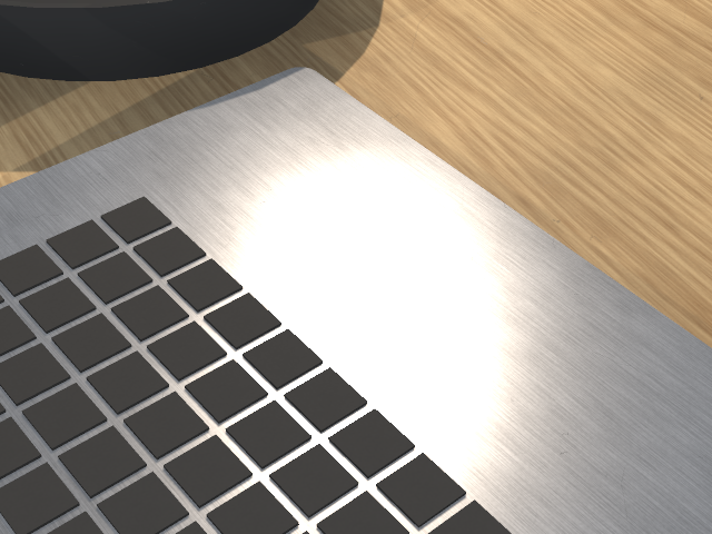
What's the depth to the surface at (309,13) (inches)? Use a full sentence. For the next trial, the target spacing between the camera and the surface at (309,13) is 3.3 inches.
The distance from the camera to the surface at (309,13) is 18.9 inches.
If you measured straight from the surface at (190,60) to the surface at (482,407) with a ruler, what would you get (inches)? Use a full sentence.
Measured point to point, the surface at (190,60) and the surface at (482,407) are 8 inches apart.
